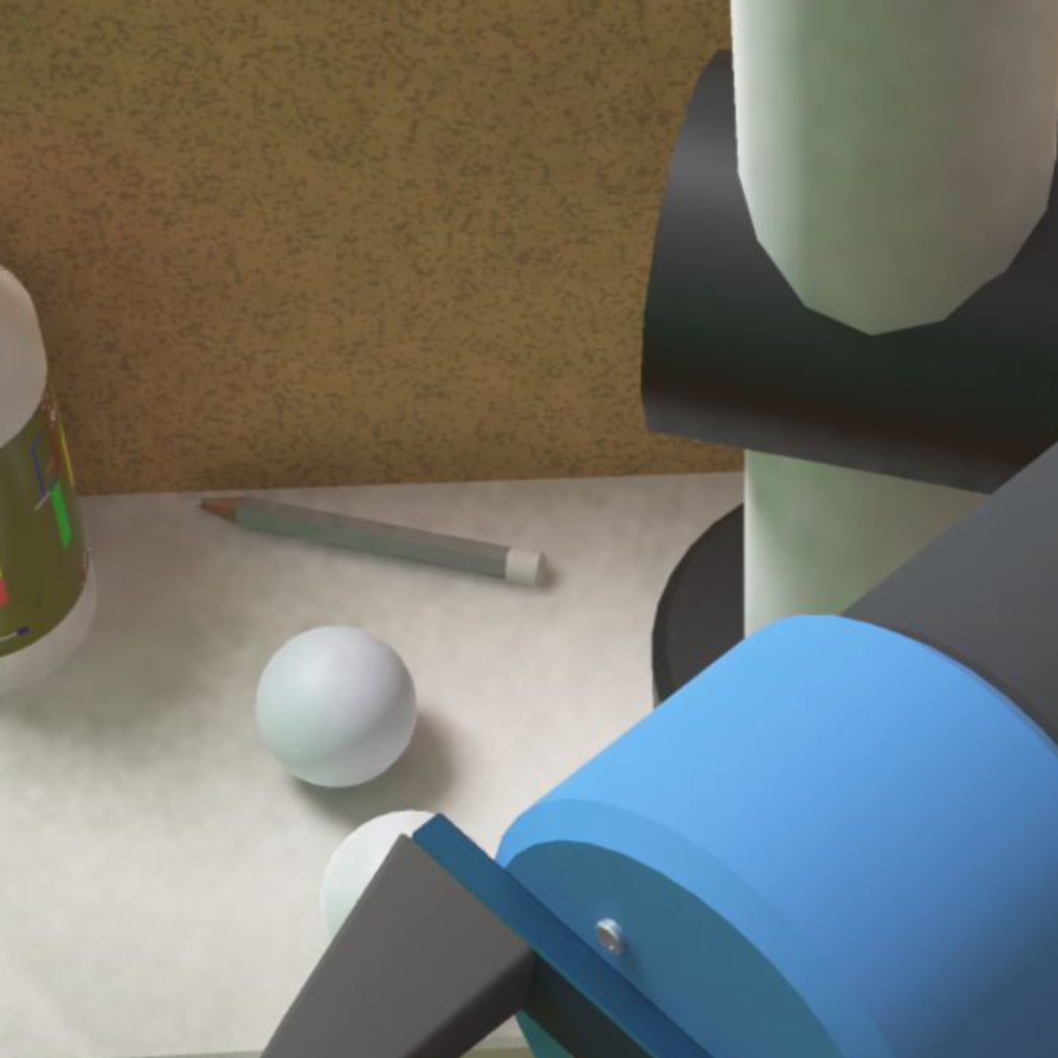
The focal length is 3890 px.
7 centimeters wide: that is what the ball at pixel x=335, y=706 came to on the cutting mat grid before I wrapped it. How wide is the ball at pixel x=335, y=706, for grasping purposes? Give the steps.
True size ≈ 7.0 cm (as stated)
So the width is 7.0 cm.
